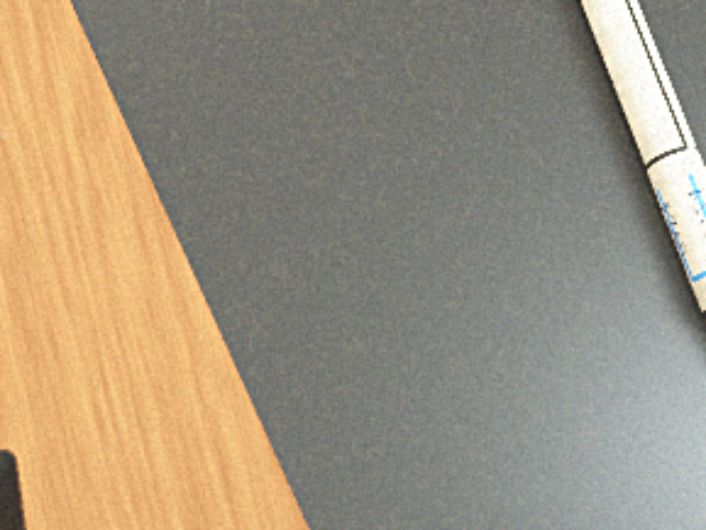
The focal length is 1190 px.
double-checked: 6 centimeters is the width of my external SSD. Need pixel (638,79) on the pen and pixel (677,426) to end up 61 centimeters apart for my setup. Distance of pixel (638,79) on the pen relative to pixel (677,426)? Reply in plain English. Between pixel (638,79) on the pen and pixel (677,426), the distance is 5.2 centimeters.
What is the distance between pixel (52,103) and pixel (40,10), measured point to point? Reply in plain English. Measured in 3D, the distance from pixel (52,103) to pixel (40,10) is 1.5 centimeters.
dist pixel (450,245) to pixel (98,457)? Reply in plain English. In the real scene, pixel (450,245) and pixel (98,457) are separated by 5.7 centimeters, point to point.
